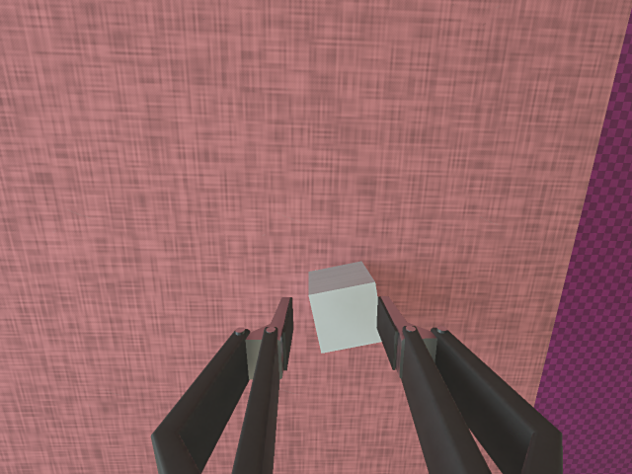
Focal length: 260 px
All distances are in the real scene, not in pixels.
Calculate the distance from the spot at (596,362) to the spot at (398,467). About 1.379 metres.
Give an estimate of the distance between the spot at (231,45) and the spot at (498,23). About 0.213 metres.
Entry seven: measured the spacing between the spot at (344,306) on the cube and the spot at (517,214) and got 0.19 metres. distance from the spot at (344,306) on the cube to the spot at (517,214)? 0.19 metres.
